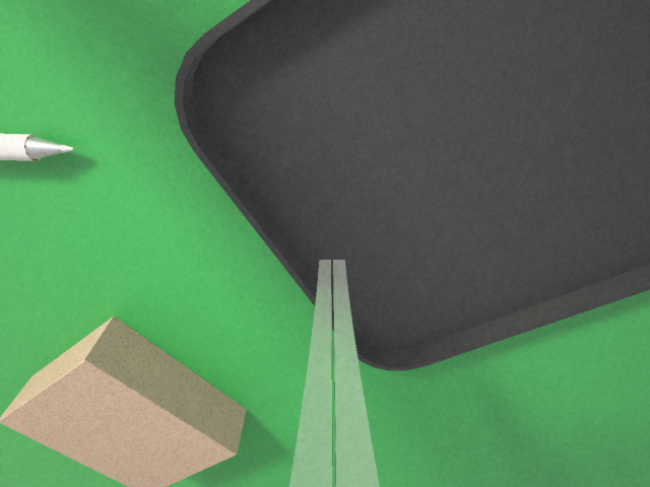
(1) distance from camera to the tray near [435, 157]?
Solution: About 213 mm
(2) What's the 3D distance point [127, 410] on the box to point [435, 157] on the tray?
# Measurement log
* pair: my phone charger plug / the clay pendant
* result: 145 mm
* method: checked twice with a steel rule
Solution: About 264 mm
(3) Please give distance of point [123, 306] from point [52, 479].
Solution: About 282 mm
